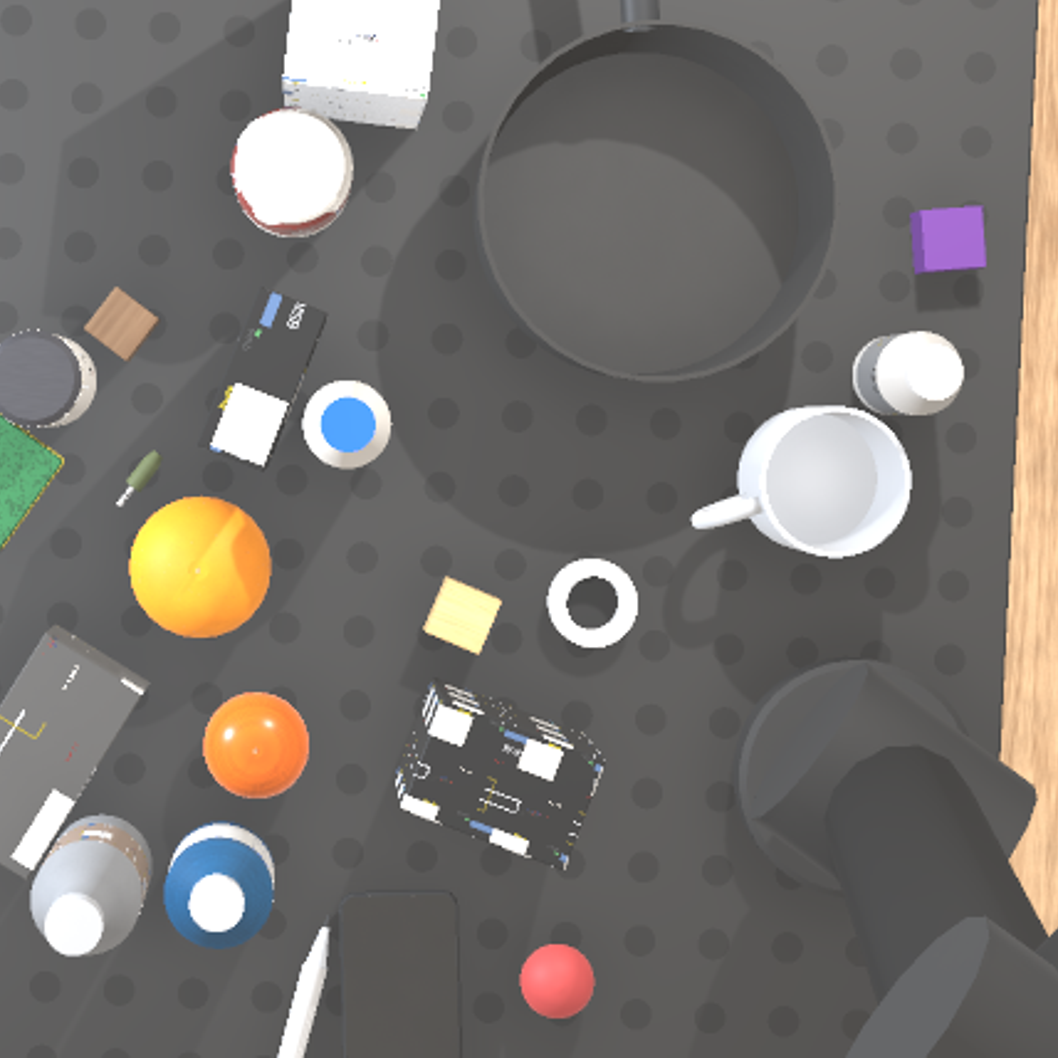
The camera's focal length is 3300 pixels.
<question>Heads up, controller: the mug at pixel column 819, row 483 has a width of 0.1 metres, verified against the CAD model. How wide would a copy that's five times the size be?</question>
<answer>0.5 metres</answer>
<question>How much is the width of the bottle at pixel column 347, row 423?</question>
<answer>~0.05 metres</answer>
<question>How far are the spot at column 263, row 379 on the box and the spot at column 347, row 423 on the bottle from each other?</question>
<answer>~0.06 metres</answer>
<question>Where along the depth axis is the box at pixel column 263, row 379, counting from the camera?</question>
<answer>~1.83 metres</answer>
